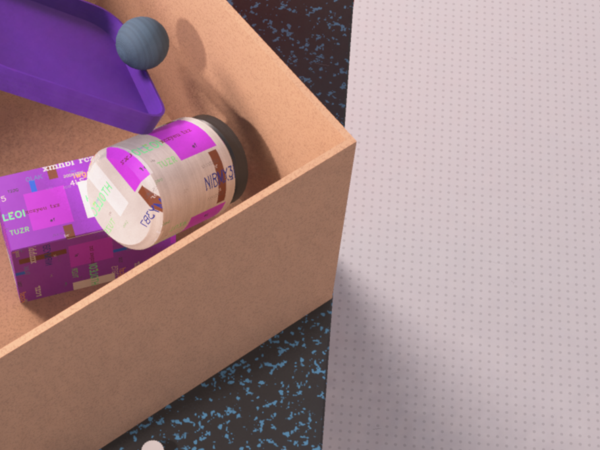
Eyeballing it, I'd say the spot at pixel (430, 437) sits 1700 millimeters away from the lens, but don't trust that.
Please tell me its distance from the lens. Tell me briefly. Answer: The distance between the lens and the spot at pixel (430, 437) is 2032 millimeters.
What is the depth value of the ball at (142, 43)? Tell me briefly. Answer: The ball at (142, 43) sits 1156 millimeters from the camera.
